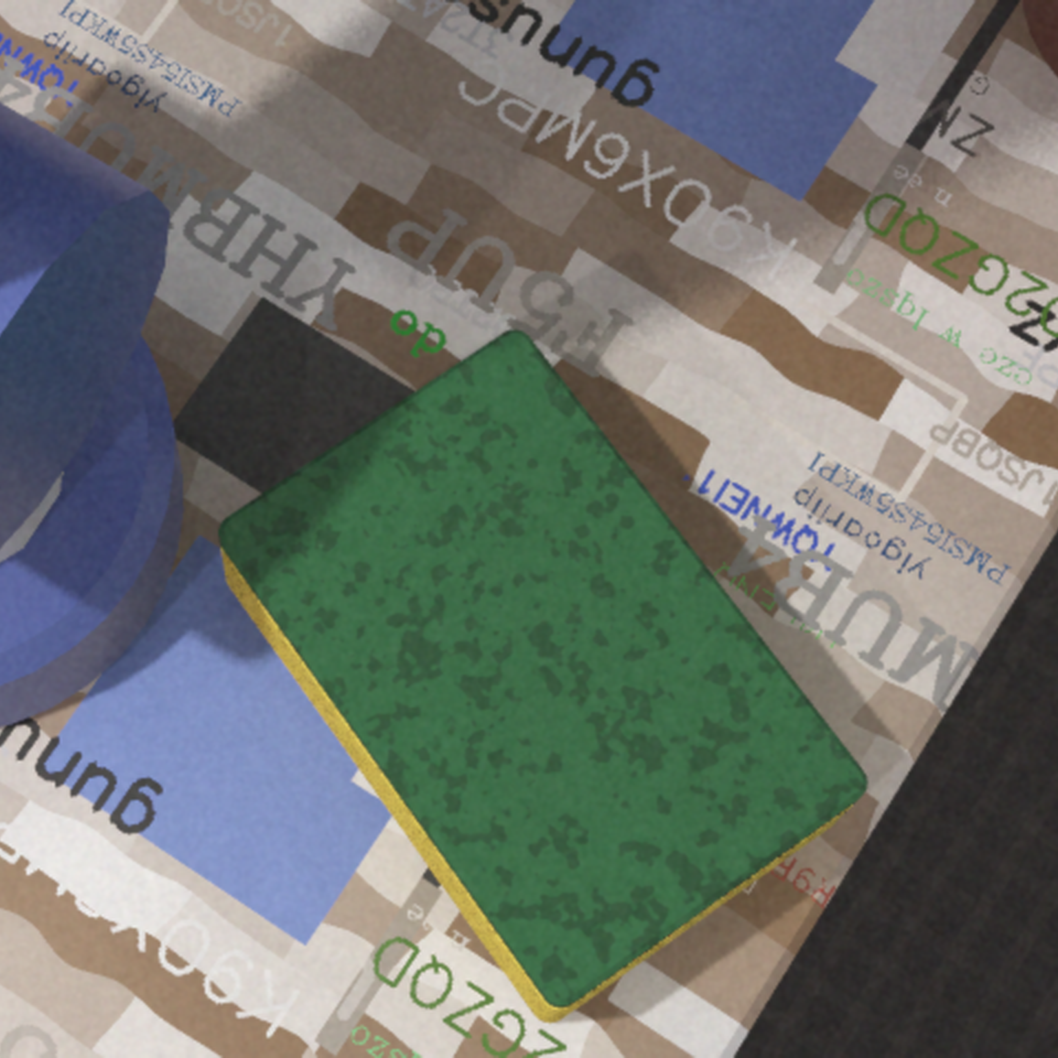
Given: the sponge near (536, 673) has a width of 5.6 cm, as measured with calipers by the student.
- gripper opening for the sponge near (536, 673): 5.6 cm.
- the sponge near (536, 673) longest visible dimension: 8.4 cm.
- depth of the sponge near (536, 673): 37 cm.
